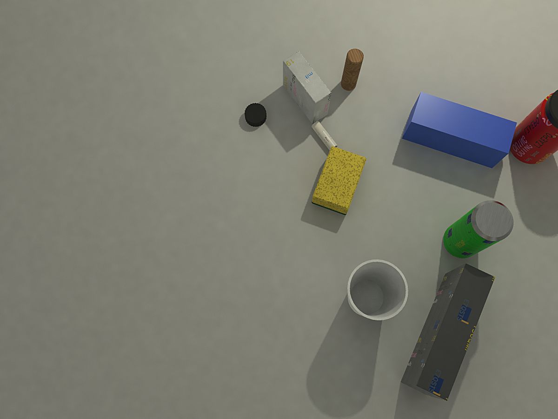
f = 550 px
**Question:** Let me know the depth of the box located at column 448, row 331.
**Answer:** The distance between the lens and the box located at column 448, row 331 is 69.2 centimetres.

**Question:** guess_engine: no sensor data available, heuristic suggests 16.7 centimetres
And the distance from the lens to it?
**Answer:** The distance between the lens and the box located at column 448, row 331 is 69.2 centimetres.

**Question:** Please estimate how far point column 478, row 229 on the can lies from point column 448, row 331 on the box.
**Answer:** Going straight from point column 478, row 229 on the can to point column 448, row 331 on the box covers 13.4 centimetres.

